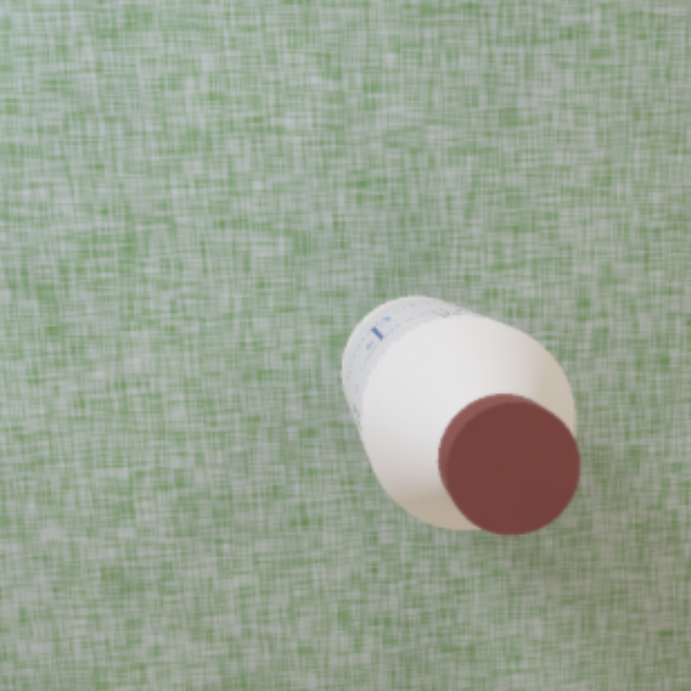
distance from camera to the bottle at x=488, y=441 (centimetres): 22
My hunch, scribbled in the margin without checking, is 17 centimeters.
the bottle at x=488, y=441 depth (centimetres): 22
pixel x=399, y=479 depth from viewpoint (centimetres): 26
